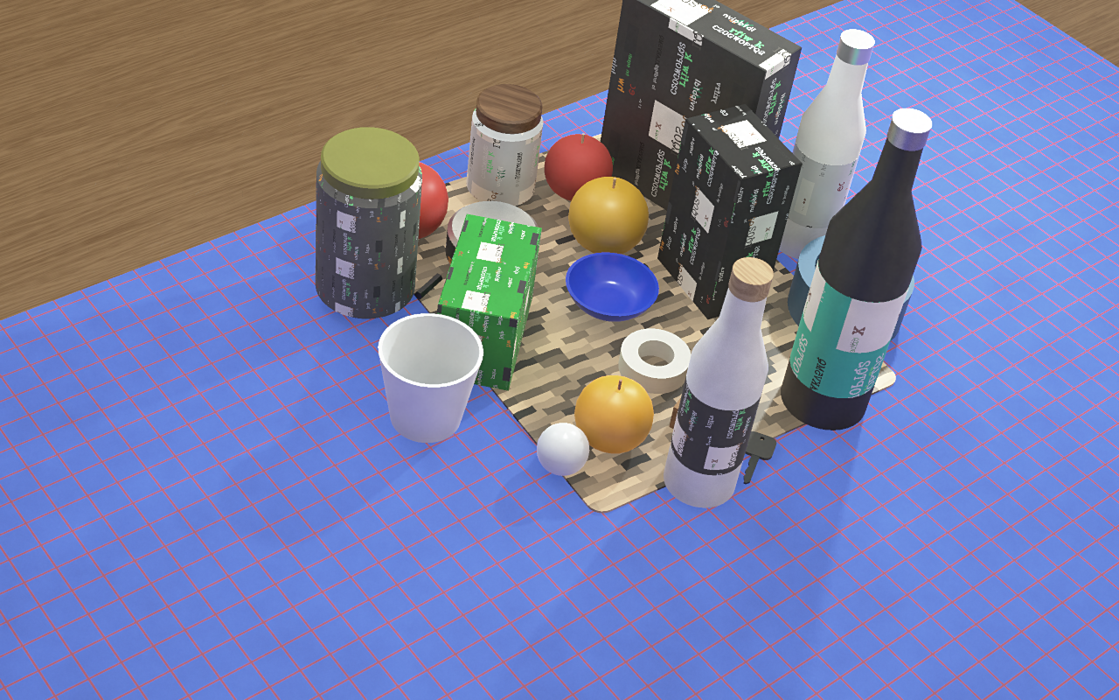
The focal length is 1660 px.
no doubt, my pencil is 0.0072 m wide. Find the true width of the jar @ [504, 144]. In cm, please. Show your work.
Depth ≈ 154.2 cm
Edge pixels: (470, 139), (539, 148)
Apparent size = √((539 - 470)² + (148 - 139)²) = 70 px
Real size = depth × apparent size / focal length = 154.2 × 70 / 1660 = 6.5 cm
